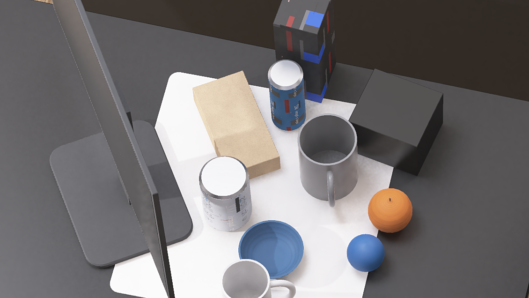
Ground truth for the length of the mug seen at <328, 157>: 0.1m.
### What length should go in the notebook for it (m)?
0.1m

